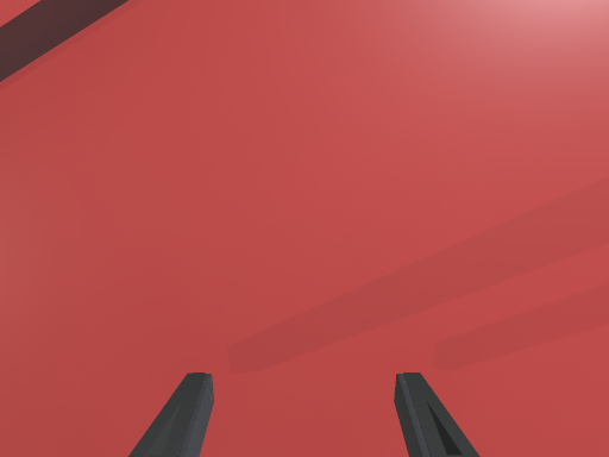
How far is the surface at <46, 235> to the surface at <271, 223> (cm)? 5 cm
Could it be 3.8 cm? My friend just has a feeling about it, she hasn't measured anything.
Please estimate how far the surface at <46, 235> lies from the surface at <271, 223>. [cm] 5 cm
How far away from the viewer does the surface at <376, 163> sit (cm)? 8.7 cm
